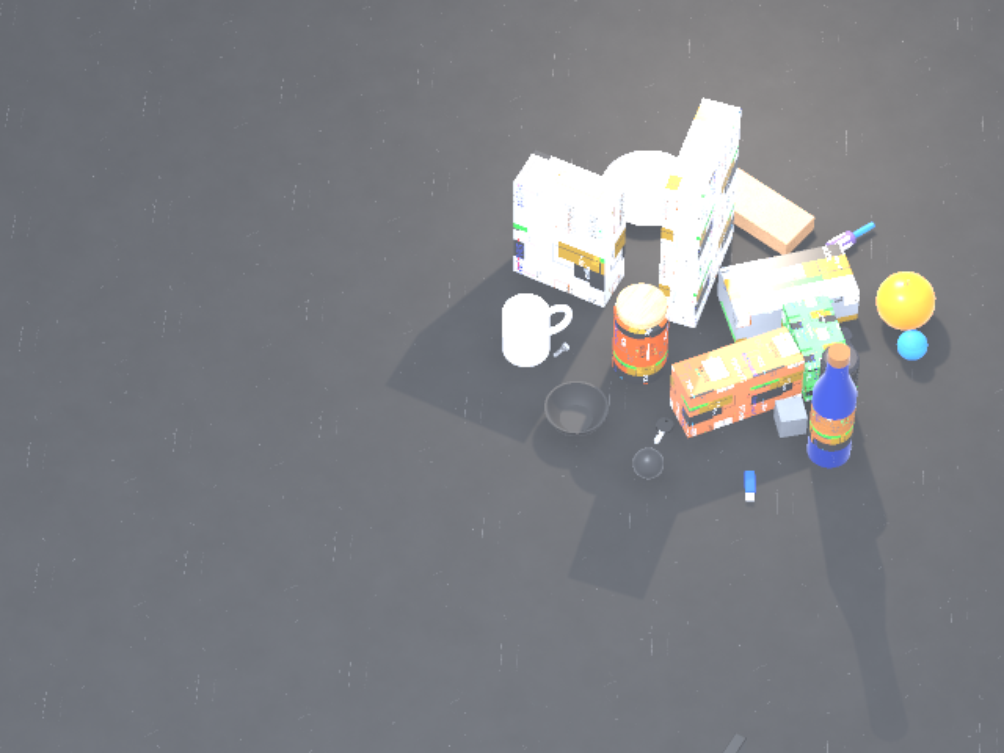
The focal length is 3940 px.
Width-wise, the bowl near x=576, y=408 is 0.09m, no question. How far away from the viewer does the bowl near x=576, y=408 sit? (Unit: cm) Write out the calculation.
Real size: about 9.0 cm, as given
Endpoints: (545, 408), (607, 408)
Size in pixels = 607 - 545 = 62 px
Distance from the camera = focal length * real size / size in pixels = 3940 * 9.0 / 62 = 571.9 cm
